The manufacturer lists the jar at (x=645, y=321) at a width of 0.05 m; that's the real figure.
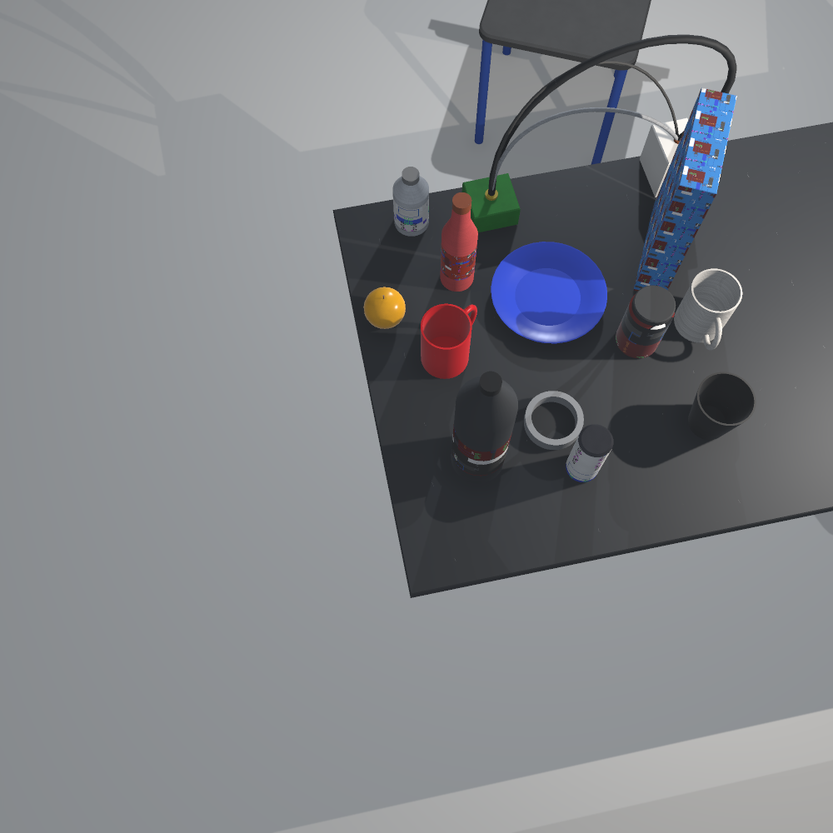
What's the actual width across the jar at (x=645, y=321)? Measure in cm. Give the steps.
Real size ≈ 5.0 cm, as given
Answer: 5.0 cm
